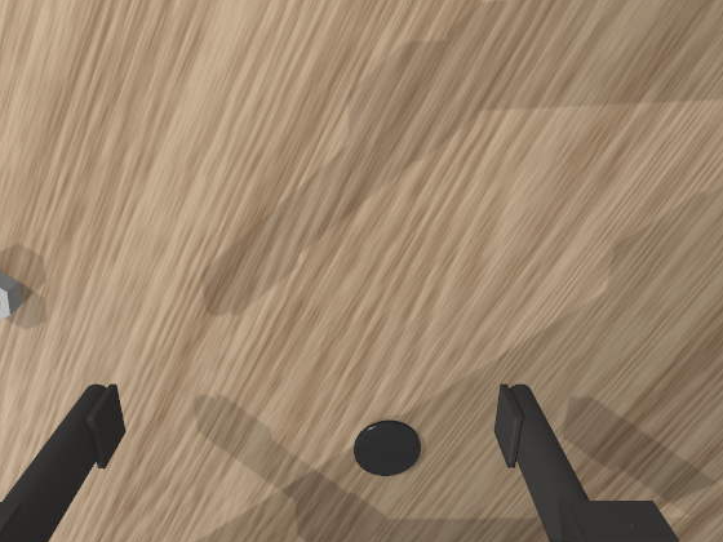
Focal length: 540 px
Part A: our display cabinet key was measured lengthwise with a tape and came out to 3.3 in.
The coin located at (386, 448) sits 7.3 in from the camera.
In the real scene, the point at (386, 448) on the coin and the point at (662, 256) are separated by 4.2 in, point to point.
